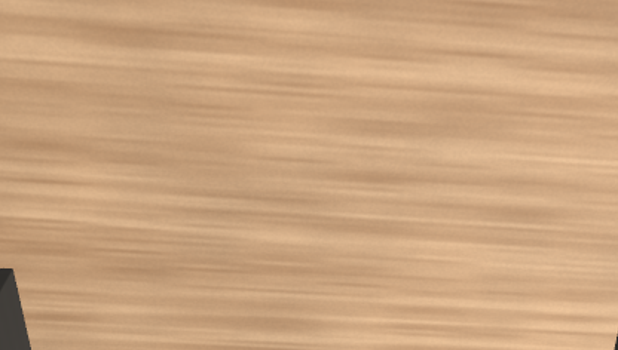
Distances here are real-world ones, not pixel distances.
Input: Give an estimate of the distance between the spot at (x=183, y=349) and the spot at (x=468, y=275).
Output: 7.9 cm
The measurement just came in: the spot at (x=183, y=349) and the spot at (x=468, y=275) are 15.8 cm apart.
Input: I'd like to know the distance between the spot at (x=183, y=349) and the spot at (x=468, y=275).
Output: 15.8 cm
